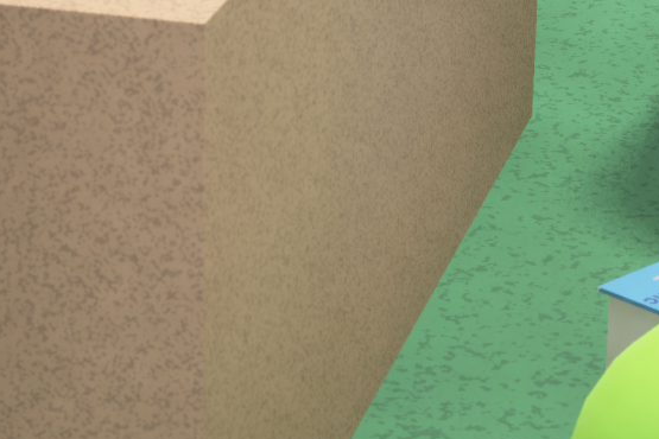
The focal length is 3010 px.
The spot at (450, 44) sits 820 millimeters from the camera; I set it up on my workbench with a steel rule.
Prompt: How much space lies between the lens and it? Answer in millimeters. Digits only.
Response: 820

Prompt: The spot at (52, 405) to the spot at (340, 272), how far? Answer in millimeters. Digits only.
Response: 121

